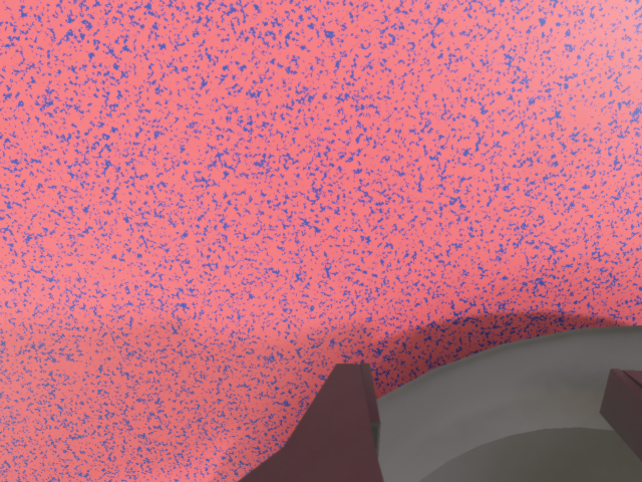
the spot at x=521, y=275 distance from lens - 0.16 m
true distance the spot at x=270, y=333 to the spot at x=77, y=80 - 0.1 m
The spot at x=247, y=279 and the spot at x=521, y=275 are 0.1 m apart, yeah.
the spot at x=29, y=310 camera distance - 0.17 m
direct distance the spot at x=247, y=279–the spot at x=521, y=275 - 0.1 m
